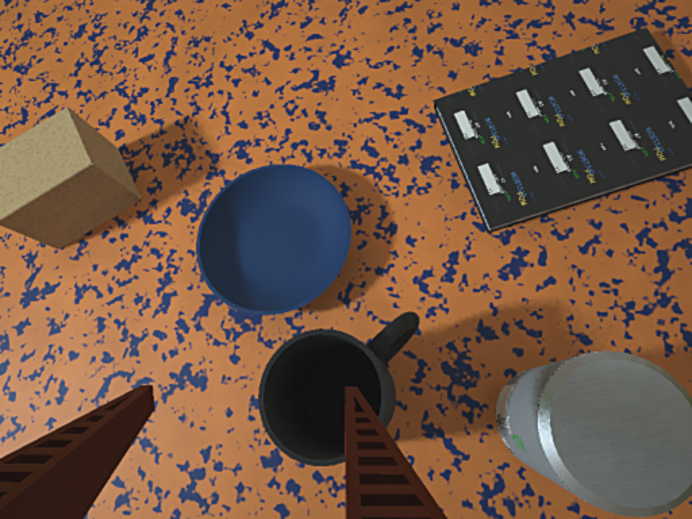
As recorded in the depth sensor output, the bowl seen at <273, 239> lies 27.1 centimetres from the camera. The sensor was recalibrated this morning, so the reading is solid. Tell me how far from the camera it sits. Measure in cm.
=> 27.1 centimetres.
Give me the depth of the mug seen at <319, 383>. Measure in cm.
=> ~24.1 centimetres.
